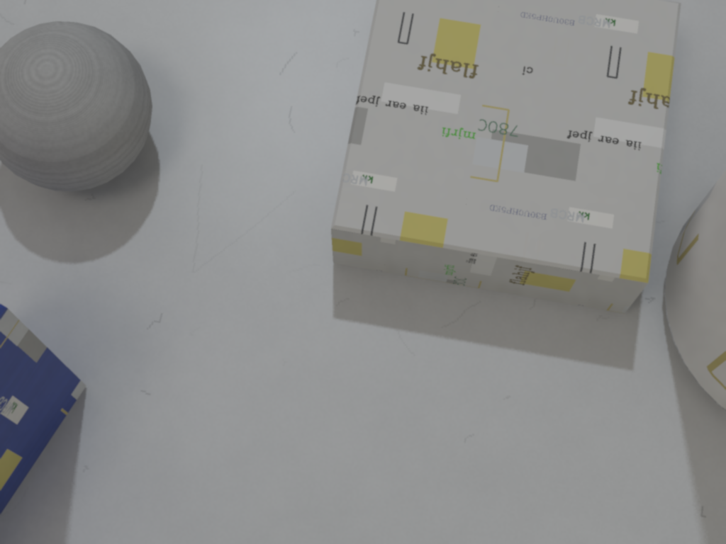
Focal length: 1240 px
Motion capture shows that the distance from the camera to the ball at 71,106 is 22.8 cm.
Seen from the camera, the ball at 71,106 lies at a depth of 22.8 cm.
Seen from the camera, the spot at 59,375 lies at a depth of 22.6 cm.
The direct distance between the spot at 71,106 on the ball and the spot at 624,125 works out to 10.4 cm.
